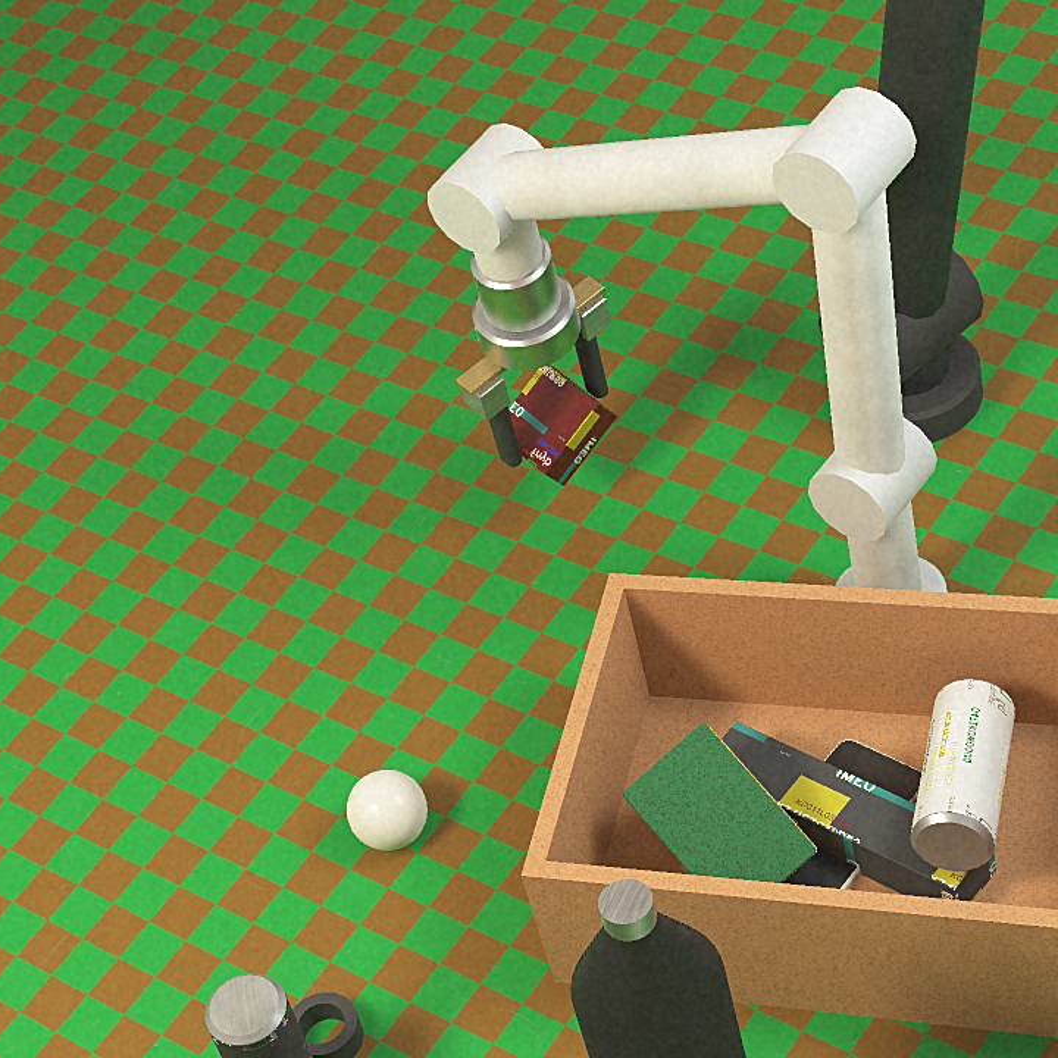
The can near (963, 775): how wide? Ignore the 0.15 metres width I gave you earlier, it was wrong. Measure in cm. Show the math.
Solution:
Depth ~ 181.7 cm
Edges: (923, 768), (1004, 781)
Span in pixels = sqrt((1004 - 923)**2 + (781 - 768)**2) = 82 px
Focal length ~ 2800 px
Real span = depth * span in pixels / focal length = 181.7 * 82 / 2800 = 5.3 cm
